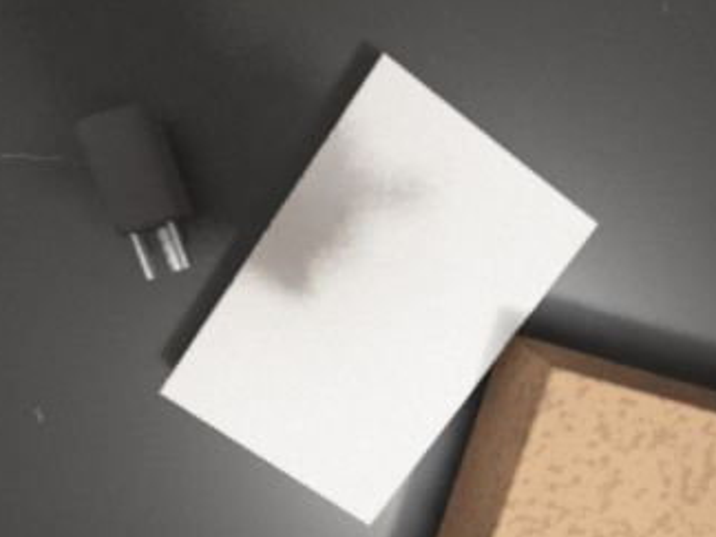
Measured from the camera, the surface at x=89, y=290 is 26.1 cm away.
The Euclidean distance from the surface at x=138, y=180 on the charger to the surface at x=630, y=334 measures 18.5 cm.
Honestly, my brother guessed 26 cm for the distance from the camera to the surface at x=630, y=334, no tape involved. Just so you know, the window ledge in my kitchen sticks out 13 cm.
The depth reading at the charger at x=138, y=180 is 22.7 cm.
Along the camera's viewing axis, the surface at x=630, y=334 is 26.4 cm out.
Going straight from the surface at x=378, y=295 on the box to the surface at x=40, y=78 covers 13.6 cm.
